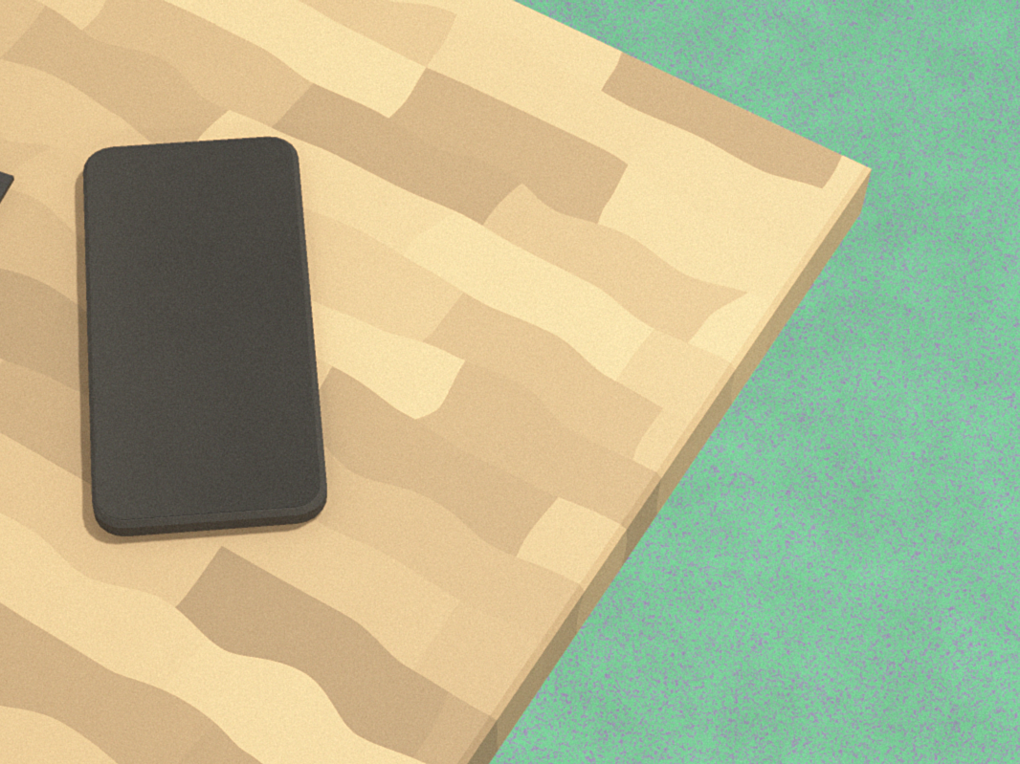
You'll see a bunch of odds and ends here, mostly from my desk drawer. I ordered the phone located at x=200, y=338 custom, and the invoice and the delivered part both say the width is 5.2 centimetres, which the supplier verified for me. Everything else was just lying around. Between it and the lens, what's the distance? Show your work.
Actual span: about 5.2 cm (given)
Endpoints: (87, 344), (313, 327)
Span in the image = sqrt((313 - 87)^2 + (344 - 327)^2) = 227 px
Focal length: about 2590 px
Distance = focal length * actual span / span in the image = 2590 * 5.2 / 227 = 59.3 cm
